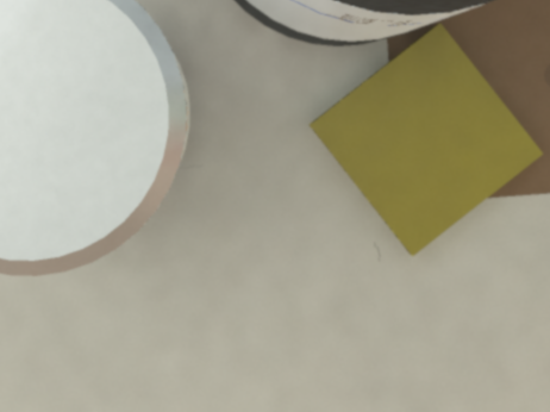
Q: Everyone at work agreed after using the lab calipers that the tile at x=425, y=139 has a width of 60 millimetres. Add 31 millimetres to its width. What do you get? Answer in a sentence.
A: Going by the figure you gave, it's 91 millimetres.
